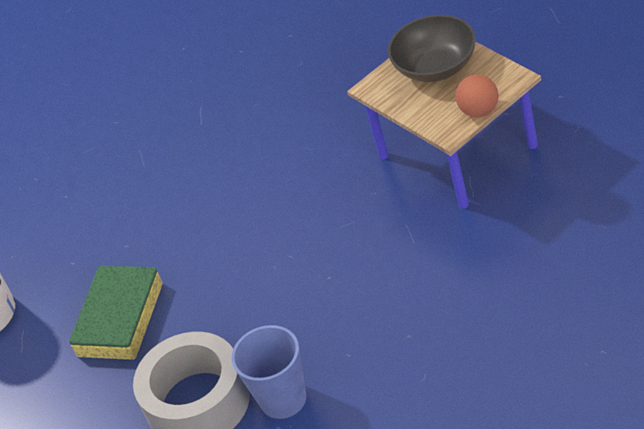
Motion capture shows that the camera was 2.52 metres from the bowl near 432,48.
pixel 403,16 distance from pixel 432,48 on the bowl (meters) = 0.31
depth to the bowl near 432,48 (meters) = 2.52
